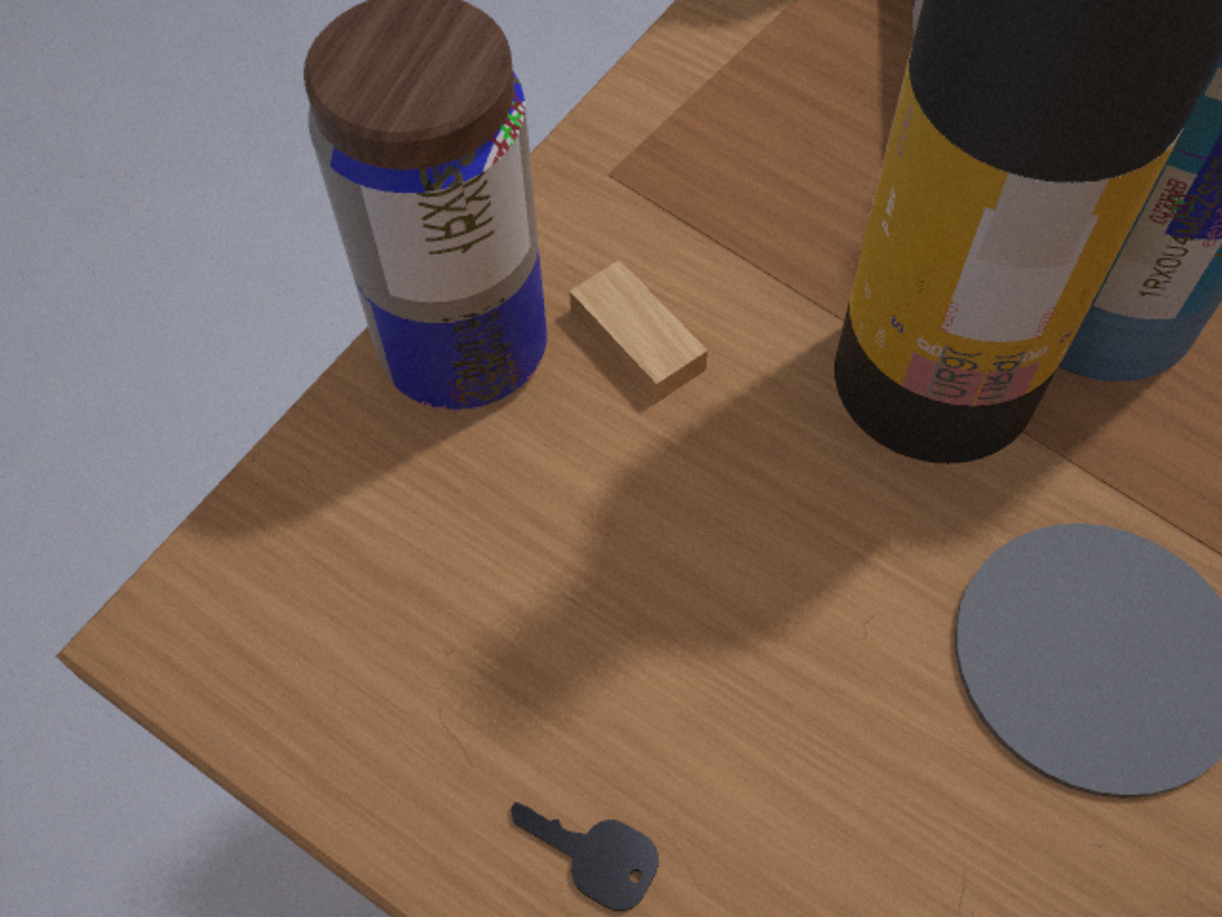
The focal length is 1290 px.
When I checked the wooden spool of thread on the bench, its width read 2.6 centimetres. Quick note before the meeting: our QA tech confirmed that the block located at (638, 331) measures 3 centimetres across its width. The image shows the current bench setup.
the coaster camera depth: 46 centimetres.
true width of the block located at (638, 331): 3 centimetres.
